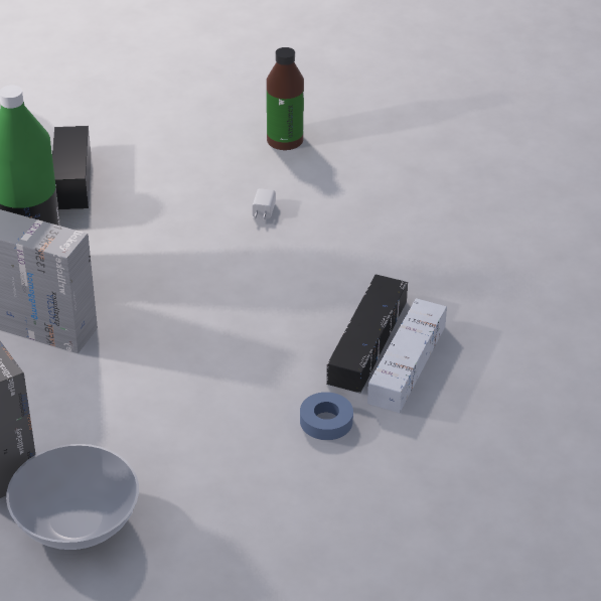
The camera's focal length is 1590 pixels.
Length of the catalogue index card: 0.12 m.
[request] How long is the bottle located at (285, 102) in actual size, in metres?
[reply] ~0.16 m.
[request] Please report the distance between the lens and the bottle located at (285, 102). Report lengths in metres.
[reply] ~2.42 m.
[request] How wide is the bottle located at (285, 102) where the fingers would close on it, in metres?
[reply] ~0.06 m.
